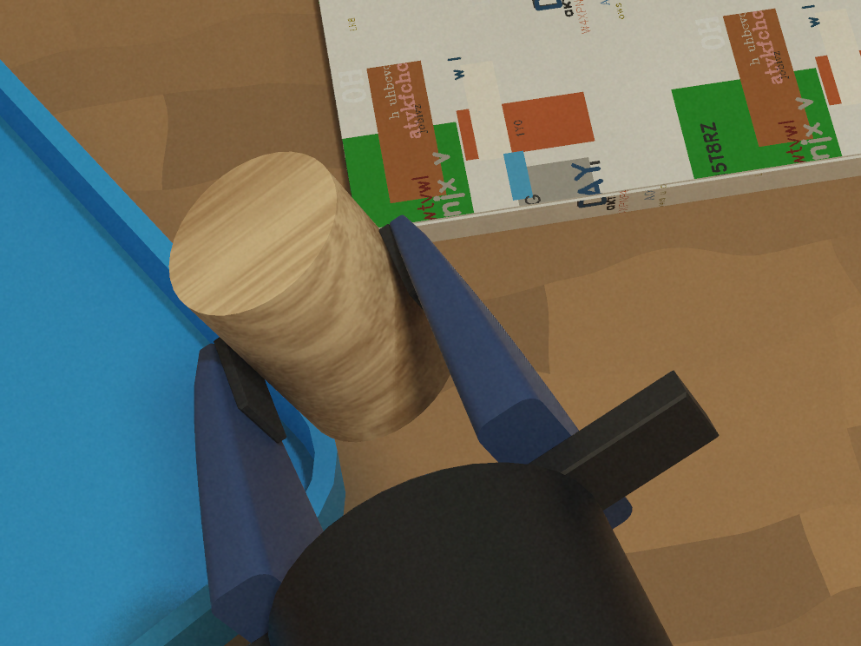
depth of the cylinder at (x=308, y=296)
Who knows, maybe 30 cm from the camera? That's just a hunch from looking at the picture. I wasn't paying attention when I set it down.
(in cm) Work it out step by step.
Actual size ~ 5.7 cm
Opposite edges: (208, 188), (426, 407)
Size in pixels = sqrt((426 - 208)**2 + (407 - 188)**2) = 309 px
Focal length ~ 1940 px
Depth = focal length * actual size / size in pixels = 1940 * 5.7 / 309 = 35.8 cm
